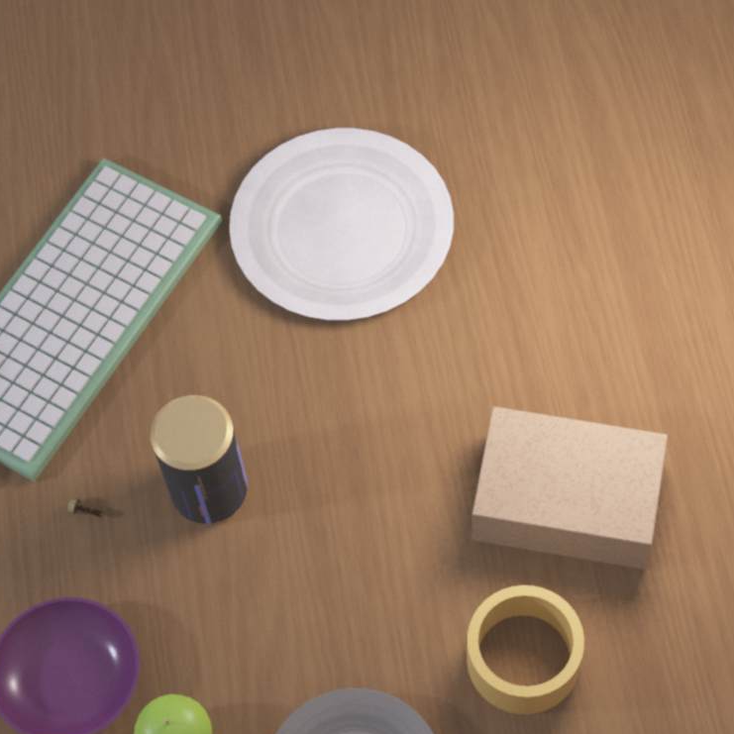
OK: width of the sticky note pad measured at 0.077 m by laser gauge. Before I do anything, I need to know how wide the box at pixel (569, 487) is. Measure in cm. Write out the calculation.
Depth ≈ 149.1 cm
Edges: (480, 472), (657, 502)
Size in the image = √((657 − 480)² + (502 − 472)²) = 180 px
Focal length ≈ 1810 px
Real size = depth × size in the image ÷ focal length = 149.1 × 180 ÷ 1810 = 14.8 cm
